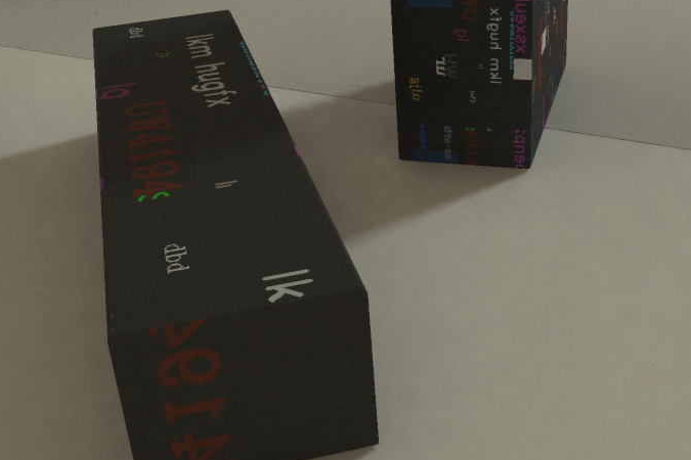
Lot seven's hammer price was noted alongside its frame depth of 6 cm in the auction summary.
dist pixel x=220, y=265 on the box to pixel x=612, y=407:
8.3 cm.
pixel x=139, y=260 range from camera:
19.4 cm.
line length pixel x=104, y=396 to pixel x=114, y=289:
4.1 cm.
